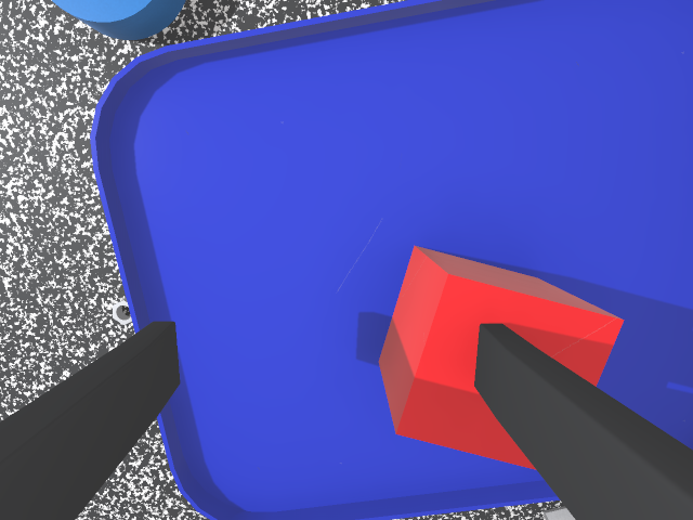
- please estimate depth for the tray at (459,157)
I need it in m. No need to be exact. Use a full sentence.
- The distance between the lens and the tray at (459,157) is 0.17 meters.
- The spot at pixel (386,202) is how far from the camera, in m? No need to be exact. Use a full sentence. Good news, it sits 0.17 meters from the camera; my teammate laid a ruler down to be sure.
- The depth of the spot at pixel (386,202) is 0.17 meters.
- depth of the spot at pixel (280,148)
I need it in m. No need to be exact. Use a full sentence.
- Measured from the camera, the spot at pixel (280,148) is 0.16 meters away.
